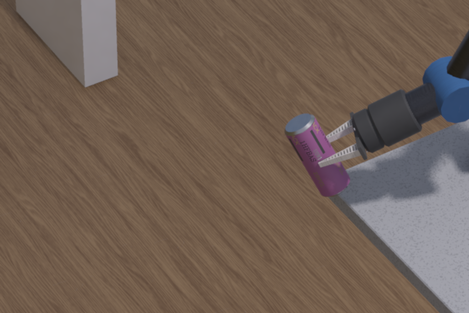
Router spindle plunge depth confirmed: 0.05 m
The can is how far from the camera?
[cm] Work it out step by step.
Actual size ≈ 14.1 cm
Endpoints: (294, 117), (339, 193)
Size in pixels = √((339 − 294)² + (193 − 117)²) = 88 px
Focal length ≈ 2160 px
Depth = focal length × actual size ÷ size in pixels = 2160 × 14.1 ÷ 88 = 346.1 cm
